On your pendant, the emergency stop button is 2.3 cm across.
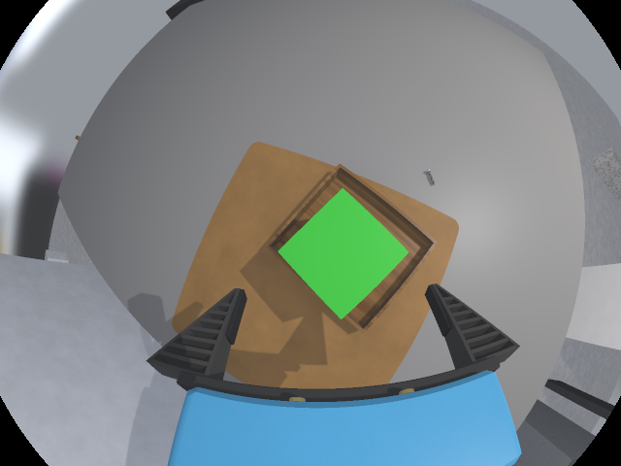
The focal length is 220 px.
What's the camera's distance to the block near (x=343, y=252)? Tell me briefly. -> Maybe 14 cm.
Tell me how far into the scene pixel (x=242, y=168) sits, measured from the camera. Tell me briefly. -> 24 cm or so.
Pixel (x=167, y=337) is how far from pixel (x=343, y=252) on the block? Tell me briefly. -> I'd say 26 cm.
